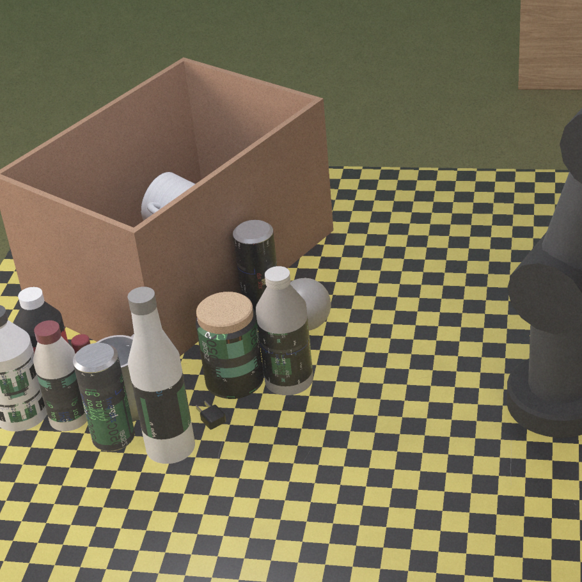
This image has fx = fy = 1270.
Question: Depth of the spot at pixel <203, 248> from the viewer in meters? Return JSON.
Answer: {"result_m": 1.64}

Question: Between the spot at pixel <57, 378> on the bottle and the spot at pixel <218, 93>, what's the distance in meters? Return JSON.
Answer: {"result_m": 0.55}

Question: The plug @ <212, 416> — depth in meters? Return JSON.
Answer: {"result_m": 1.55}

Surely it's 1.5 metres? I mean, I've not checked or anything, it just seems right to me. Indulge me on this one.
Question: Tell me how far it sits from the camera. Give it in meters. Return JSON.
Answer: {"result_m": 1.55}

